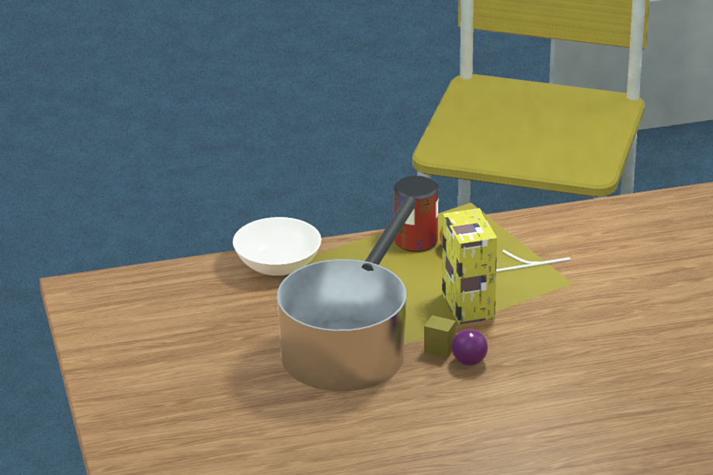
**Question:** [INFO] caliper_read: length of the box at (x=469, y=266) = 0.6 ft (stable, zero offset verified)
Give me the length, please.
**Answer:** 0.6 ft, as you mentioned.

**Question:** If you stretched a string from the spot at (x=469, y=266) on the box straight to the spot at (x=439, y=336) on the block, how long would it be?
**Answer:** Straight line: 0.4 ft.

